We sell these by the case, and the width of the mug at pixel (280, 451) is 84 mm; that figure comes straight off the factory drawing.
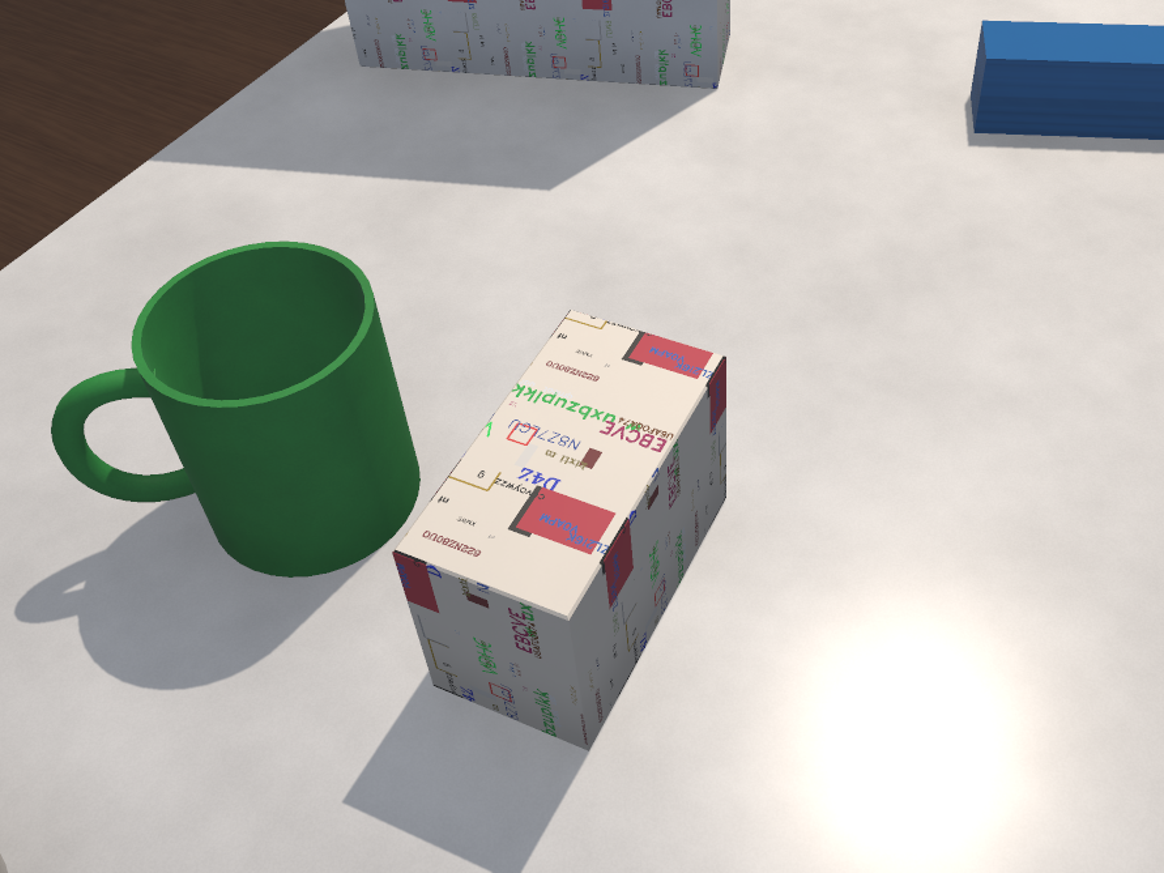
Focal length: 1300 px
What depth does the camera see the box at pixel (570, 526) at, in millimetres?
Depth: 289 mm.
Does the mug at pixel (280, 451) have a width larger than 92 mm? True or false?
false
